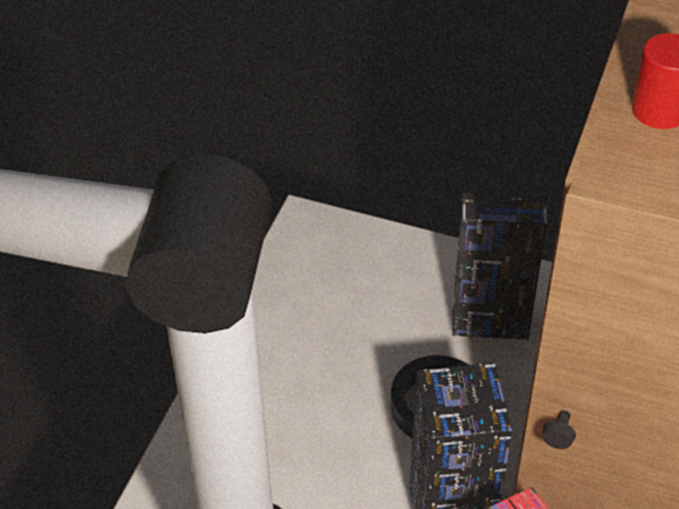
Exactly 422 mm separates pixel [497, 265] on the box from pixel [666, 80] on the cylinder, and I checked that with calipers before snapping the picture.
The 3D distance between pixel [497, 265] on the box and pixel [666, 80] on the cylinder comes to 422 mm.
